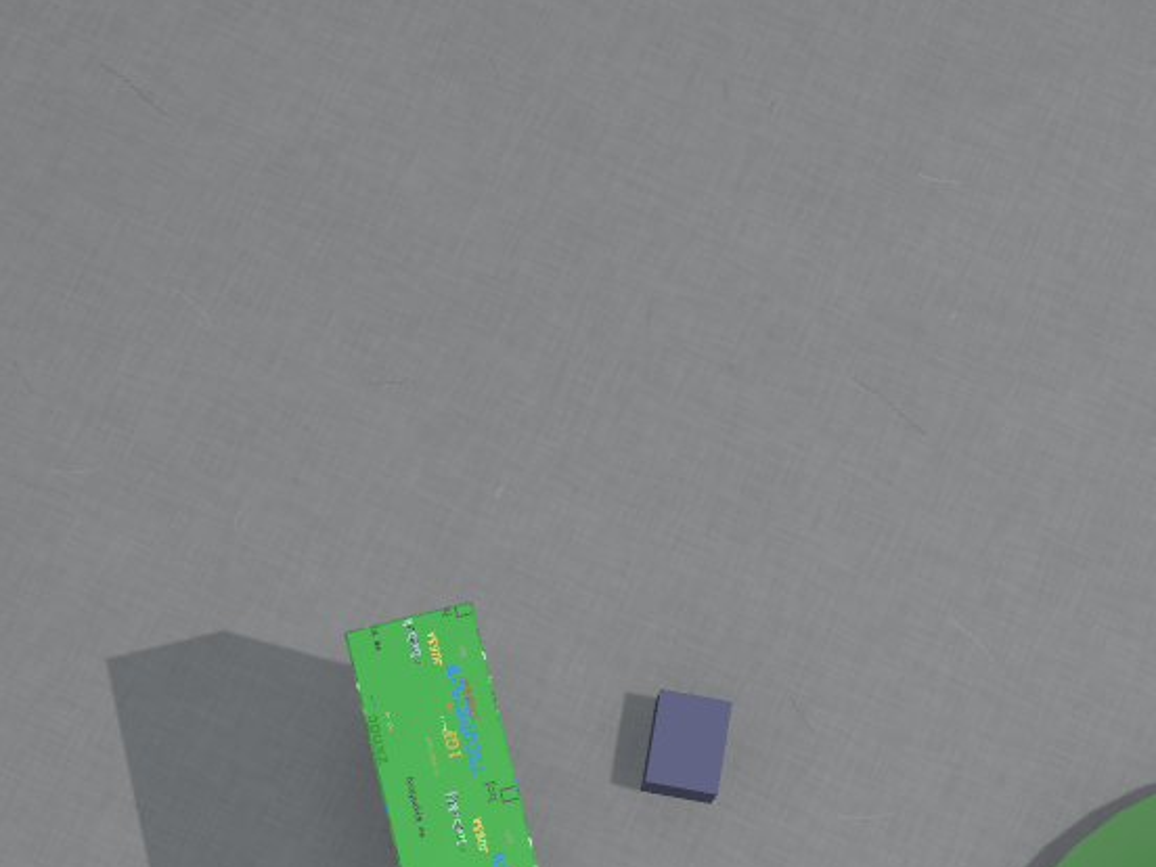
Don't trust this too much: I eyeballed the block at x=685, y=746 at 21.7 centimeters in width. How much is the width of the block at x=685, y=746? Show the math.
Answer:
Distance ≈ 88.2 cm
Edge pixels: (649, 740), (723, 752)
Apparent size = √((723 − 649)² + (752 − 740)²) = 75 px
Focal length ≈ 2520 px
Real size = distance × apparent size / focal length = 88.2 × 75 / 2520 = 2.6 cm
